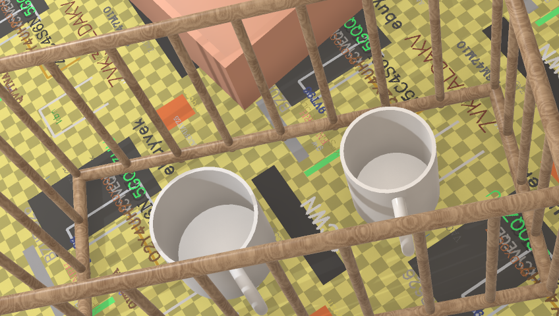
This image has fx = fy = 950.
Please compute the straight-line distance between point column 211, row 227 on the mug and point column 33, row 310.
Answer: 169 mm
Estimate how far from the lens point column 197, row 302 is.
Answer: 787 mm
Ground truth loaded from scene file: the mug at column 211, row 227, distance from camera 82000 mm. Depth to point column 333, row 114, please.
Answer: 807 mm
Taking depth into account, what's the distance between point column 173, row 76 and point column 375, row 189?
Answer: 266 mm
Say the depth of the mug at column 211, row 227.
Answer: Roughly 809 mm. The 82000 mm figure must have the wrong number or unit.
